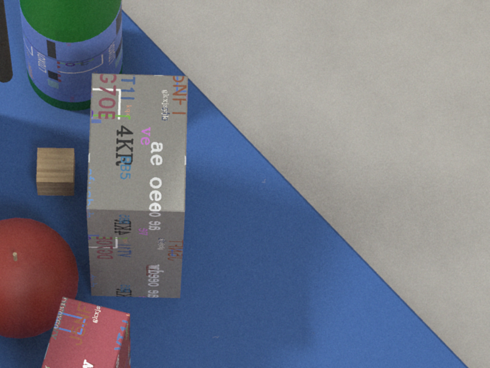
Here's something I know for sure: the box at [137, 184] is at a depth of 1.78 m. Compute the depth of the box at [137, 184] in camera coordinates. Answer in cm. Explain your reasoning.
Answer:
Depth ≈ 178.0 cm, as given
Answer: 178.0 cm
